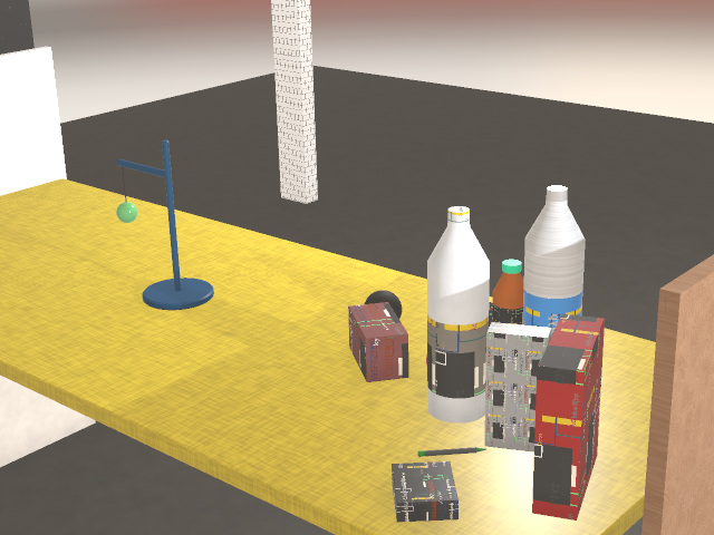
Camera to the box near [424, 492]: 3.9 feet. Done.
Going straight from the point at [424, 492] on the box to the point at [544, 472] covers 0.4 feet.
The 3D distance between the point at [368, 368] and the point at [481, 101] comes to 13.8 feet.
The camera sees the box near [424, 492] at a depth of 3.9 feet.
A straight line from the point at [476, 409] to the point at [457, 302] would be 0.5 feet long.
